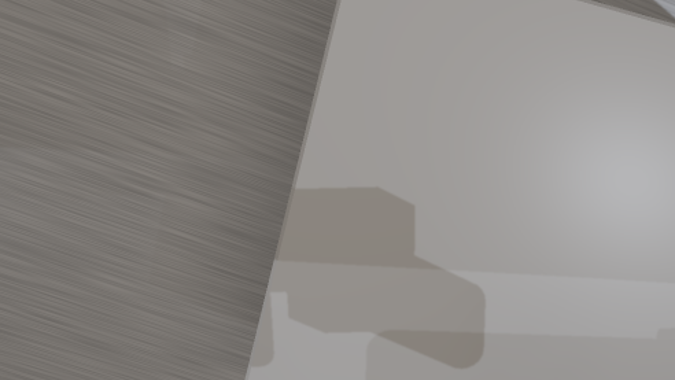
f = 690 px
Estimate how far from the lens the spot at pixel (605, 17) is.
roughly 0.143 meters
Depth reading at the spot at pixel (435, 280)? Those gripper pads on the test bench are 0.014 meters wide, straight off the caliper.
roughly 0.16 meters
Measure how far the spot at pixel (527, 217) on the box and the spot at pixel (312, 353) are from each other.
roughly 0.06 meters
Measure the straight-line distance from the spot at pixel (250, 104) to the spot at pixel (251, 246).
roughly 0.049 meters
